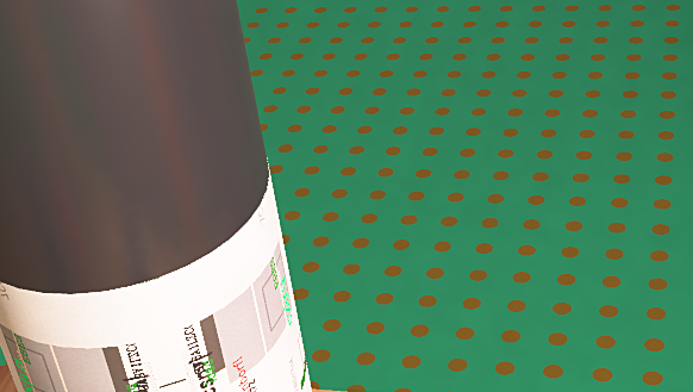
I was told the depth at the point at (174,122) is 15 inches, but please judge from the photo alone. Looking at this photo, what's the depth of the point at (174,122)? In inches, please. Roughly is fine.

12 inches

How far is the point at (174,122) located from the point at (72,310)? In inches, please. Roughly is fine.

2 inches

